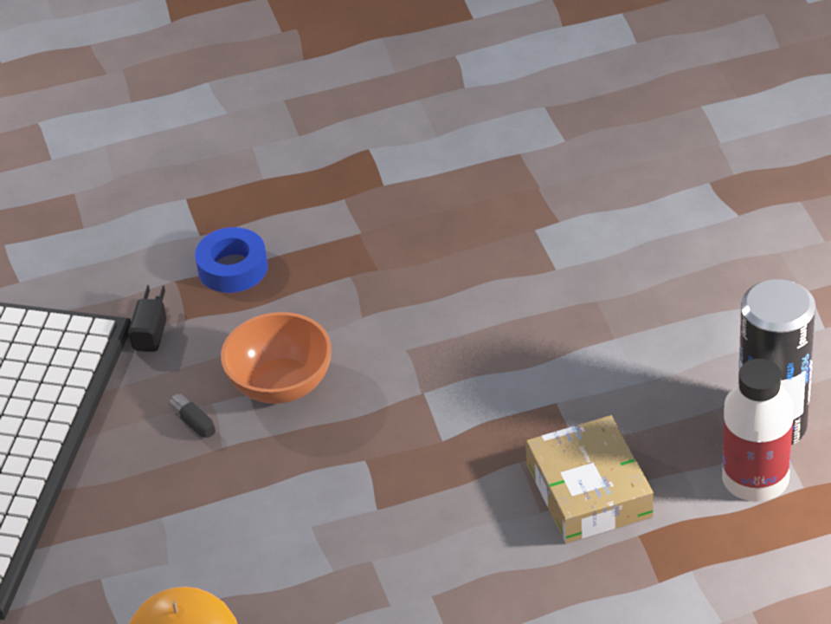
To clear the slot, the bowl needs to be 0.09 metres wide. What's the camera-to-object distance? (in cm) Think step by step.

Physical size ≈ 8.5 cm
Endpoints: (221, 357), (330, 357)
Size in pixels = 330 - 221 = 109 px
Focal length ≈ 2490 px
Distance from the camera = focal length × physical size / size in pixels = 2490 × 8.5 / 109 = 194.2 cm
